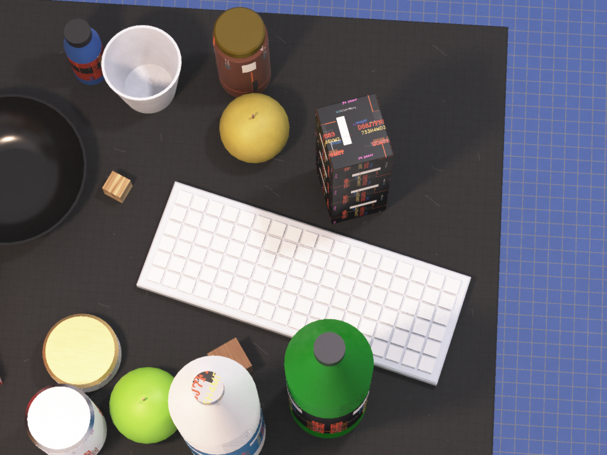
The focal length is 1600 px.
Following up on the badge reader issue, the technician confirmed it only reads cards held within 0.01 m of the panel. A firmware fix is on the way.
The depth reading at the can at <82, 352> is 1.78 m.
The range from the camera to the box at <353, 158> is 1.65 m.
